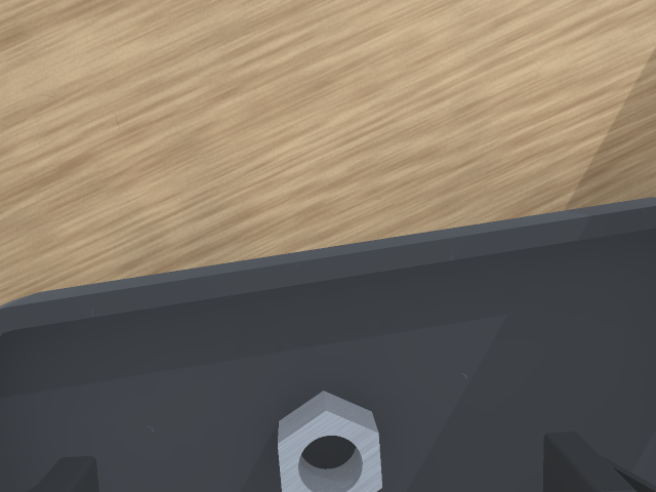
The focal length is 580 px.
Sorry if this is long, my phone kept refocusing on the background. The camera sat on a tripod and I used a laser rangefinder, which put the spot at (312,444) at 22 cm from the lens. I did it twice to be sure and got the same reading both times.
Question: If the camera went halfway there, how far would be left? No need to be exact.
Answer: That would be 11 cm.

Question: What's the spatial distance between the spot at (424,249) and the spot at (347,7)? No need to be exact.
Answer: Straight line: 9 cm.

